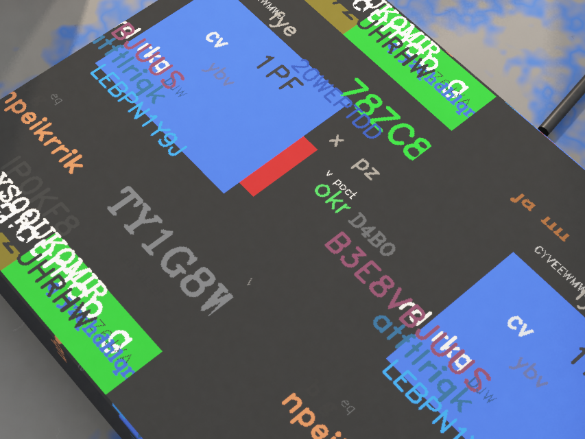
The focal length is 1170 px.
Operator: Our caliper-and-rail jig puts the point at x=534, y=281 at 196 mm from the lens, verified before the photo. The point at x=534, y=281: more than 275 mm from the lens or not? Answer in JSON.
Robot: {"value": false}
